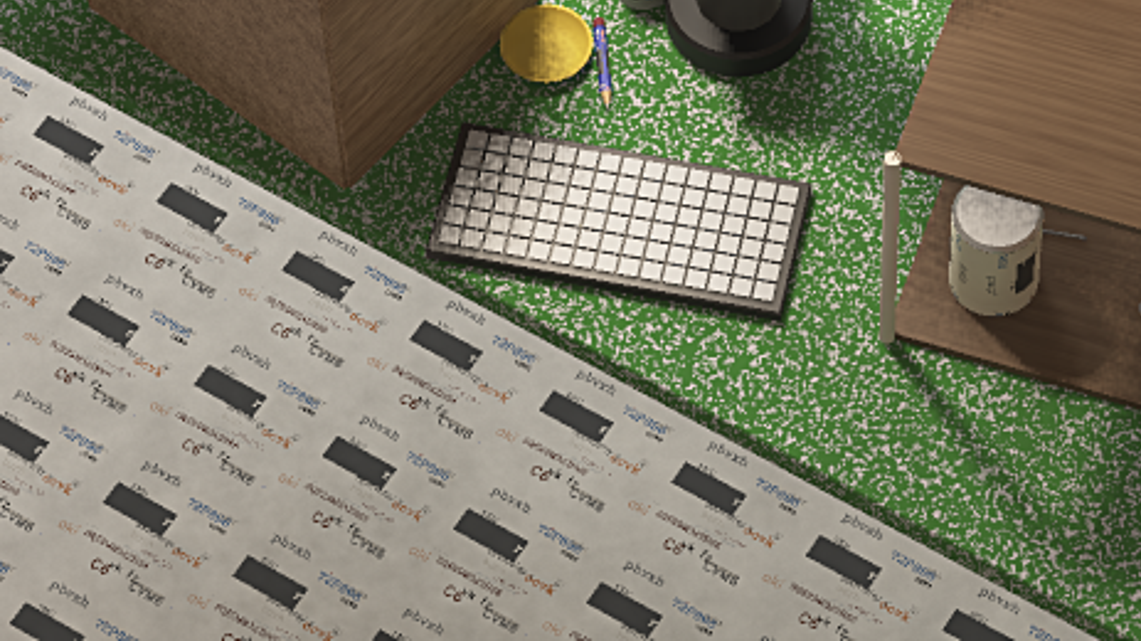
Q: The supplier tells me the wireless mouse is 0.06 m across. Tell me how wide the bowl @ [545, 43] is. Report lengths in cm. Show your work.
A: Distance from the camera ≈ 438.0 cm
Edges: (501, 43), (590, 43)
Size in pixels = 590 - 501 = 89 px
Focal length ≈ 5150 px
Real size = distance from the camera × size in pixels / focal length = 438.0 × 89 / 5150 = 7.6 cm
